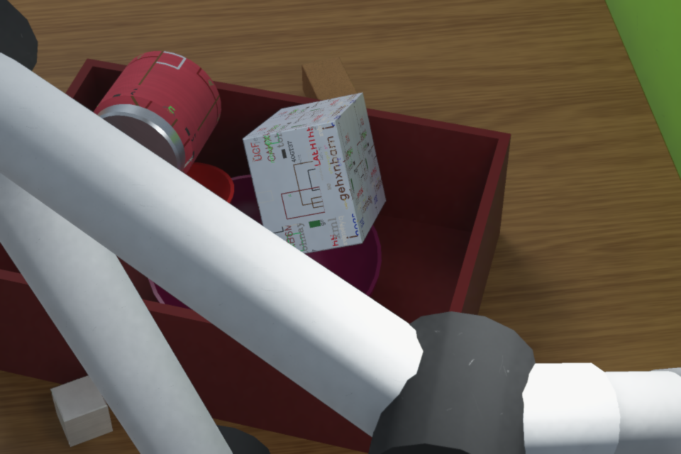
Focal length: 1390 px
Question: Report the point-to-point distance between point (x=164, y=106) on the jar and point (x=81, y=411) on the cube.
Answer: My estimate is 9.7 inches.

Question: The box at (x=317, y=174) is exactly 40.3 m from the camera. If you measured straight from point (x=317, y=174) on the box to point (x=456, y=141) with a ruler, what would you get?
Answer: Close to 7.3 inches.

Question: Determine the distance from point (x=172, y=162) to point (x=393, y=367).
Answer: 21.6 inches or so.

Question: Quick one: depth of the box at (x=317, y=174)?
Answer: I think there's been a mix-up: it looks like 40.3 inches, not 40.3 m.

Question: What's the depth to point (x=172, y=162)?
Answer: It's 43.5 inches away.

